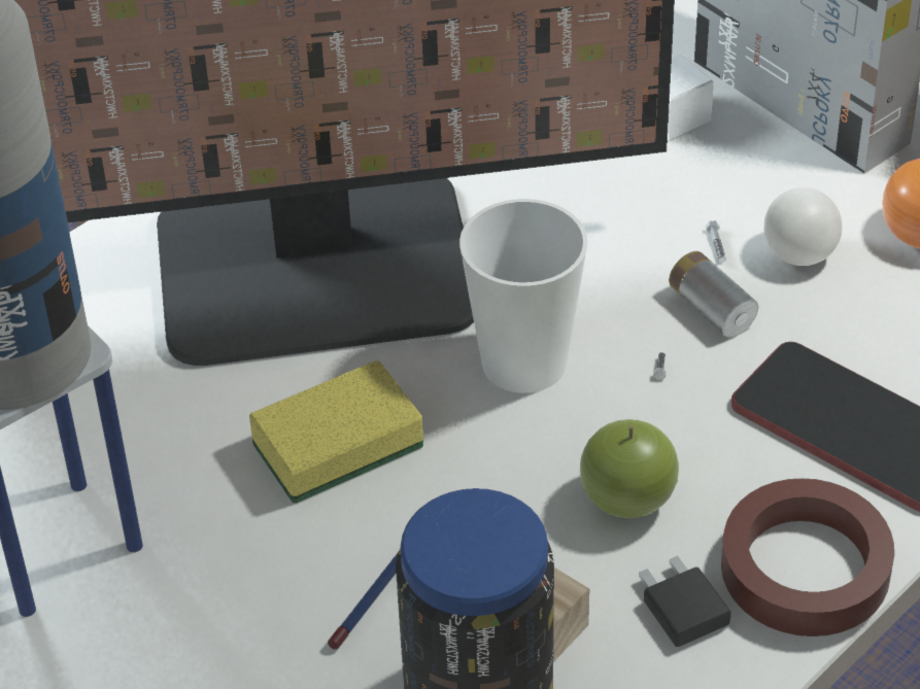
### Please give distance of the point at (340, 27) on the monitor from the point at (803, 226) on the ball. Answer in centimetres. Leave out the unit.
36

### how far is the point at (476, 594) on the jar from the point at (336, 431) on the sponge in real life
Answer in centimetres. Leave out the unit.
26.9

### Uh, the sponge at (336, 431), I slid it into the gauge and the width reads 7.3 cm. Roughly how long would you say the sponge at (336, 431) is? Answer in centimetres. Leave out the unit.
11.1

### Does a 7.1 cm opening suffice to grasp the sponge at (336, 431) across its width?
nope

